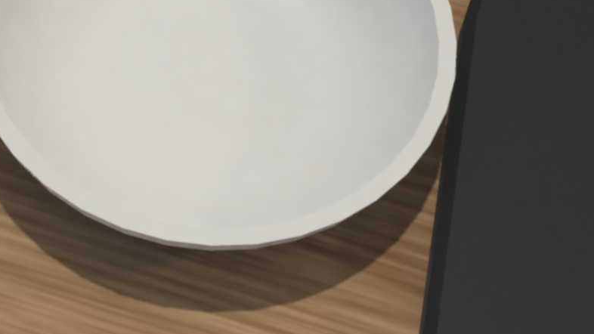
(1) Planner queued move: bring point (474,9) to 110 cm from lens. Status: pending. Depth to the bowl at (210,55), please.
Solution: Around 36.3 cm.
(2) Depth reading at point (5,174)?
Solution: Around 35 cm.
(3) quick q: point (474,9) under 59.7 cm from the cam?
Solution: Yes.
